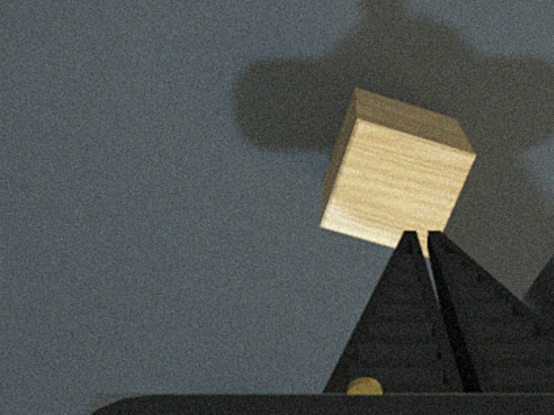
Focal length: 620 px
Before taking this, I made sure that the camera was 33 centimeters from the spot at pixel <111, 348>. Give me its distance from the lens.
From what you told me, 33 centimeters.
